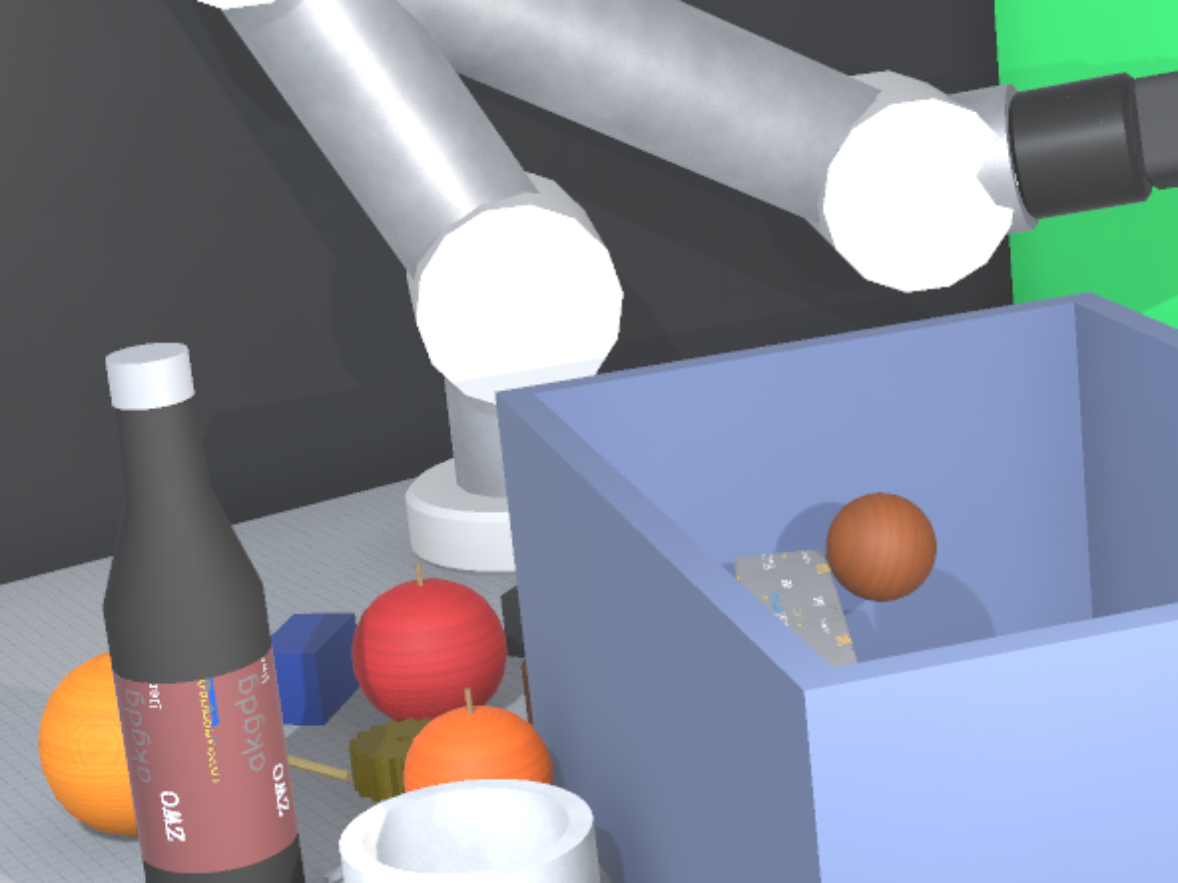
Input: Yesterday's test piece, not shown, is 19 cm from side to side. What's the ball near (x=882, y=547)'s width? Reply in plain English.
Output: My estimate is 4.2 cm.
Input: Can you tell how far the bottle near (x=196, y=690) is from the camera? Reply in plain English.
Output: It's 101 cm away.
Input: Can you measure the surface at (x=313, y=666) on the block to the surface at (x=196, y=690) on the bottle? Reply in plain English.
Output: I get 25.8 cm.
